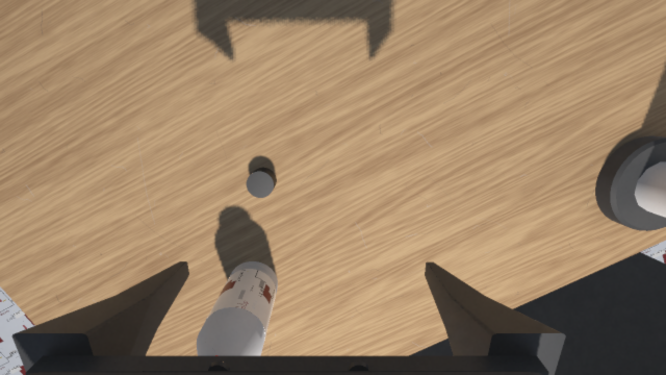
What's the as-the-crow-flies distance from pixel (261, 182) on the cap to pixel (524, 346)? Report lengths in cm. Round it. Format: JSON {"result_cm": 24}
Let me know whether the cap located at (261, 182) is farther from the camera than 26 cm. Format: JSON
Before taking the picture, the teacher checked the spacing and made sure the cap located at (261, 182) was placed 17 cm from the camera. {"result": false}
